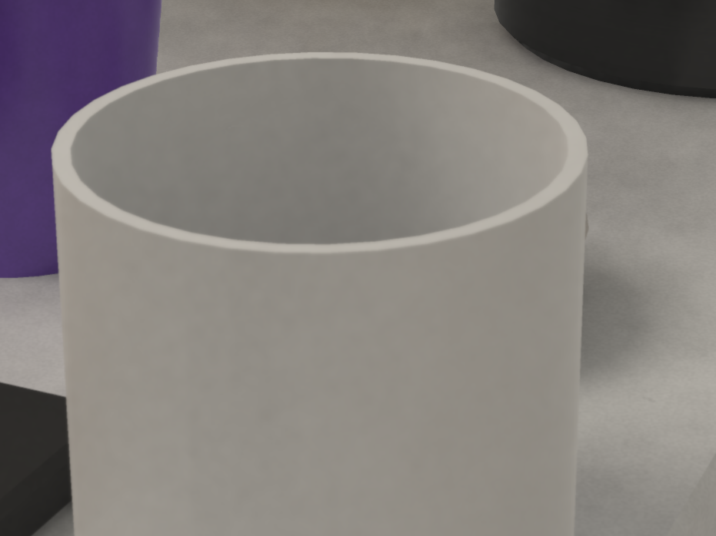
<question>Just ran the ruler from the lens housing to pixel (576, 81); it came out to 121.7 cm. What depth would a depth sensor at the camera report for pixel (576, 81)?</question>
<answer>121.7 cm.</answer>
